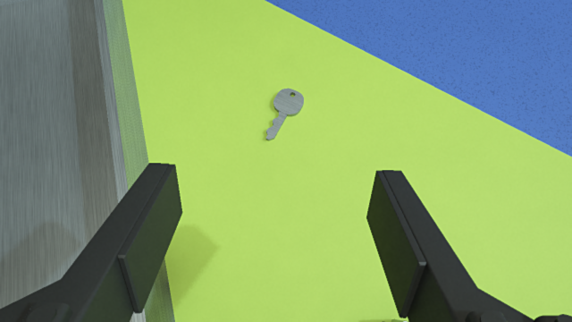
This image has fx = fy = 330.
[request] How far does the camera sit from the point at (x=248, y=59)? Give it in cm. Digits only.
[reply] 25.7
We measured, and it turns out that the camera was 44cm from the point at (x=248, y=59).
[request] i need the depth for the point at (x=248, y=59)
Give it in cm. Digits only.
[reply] 44
